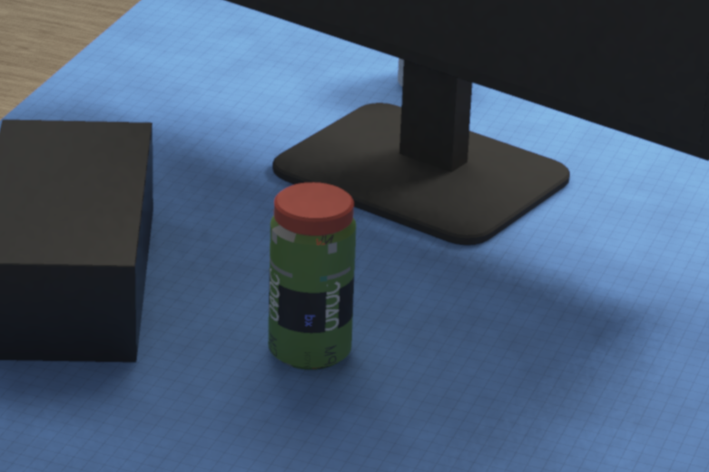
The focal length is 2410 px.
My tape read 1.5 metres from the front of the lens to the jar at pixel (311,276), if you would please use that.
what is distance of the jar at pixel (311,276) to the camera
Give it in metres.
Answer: 1.5 metres
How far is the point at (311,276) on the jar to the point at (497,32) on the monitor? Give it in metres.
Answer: approximately 0.28 metres
